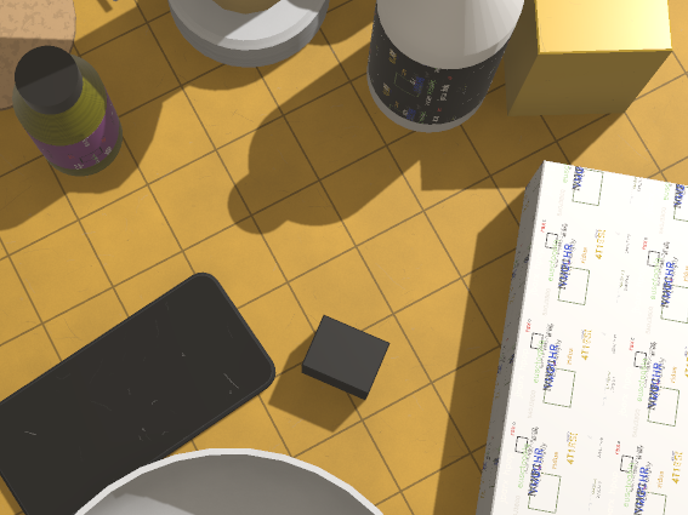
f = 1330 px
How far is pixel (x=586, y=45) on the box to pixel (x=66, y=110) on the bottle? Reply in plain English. I'd say 24.9cm.
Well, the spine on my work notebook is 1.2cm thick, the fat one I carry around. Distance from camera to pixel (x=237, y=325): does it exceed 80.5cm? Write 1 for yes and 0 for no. 0
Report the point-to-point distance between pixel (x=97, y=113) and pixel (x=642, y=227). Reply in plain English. Just about 27.3cm.
